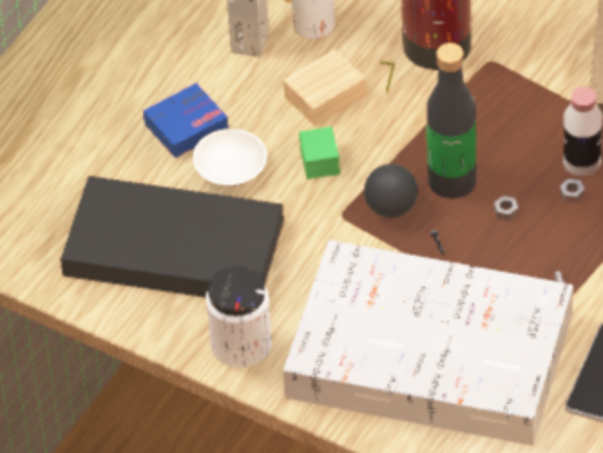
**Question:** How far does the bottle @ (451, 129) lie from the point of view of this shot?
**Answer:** 5.01 m

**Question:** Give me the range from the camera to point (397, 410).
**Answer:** 4.88 m

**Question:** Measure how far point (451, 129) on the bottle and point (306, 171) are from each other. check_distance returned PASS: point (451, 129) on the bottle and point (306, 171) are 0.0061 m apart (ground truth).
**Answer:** I think there's been a mix-up: it looks like 0.21 m, not 0.0061 m.

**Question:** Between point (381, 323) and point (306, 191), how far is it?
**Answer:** 0.28 m

